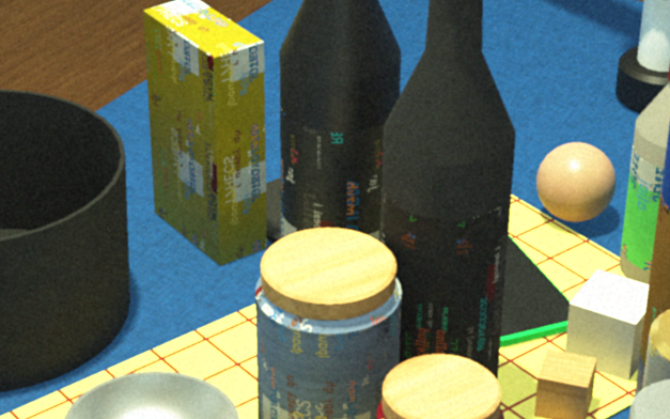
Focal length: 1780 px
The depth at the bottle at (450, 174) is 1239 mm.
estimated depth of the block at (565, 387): 1343 mm
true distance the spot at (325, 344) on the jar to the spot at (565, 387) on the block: 211 mm
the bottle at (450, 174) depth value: 1239 mm
